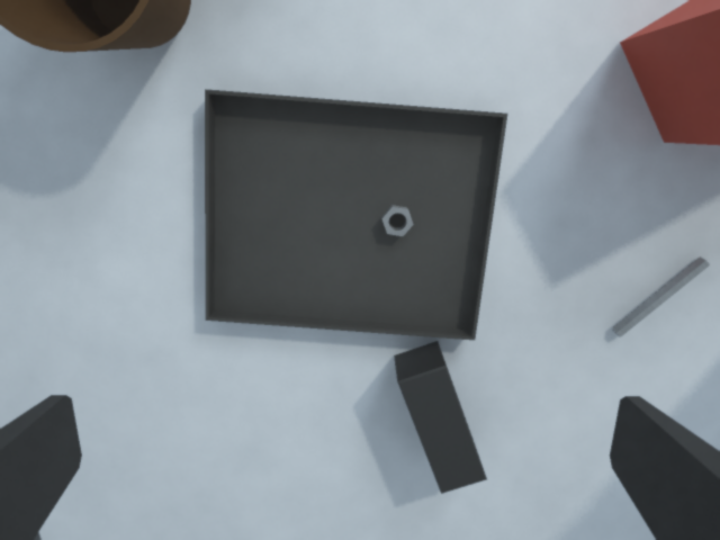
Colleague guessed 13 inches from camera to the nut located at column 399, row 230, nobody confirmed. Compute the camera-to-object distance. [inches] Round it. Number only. 12
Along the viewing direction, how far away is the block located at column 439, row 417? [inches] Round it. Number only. 12
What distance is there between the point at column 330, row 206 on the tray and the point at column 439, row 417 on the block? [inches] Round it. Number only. 5
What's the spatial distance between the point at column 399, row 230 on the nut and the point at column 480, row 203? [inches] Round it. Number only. 2
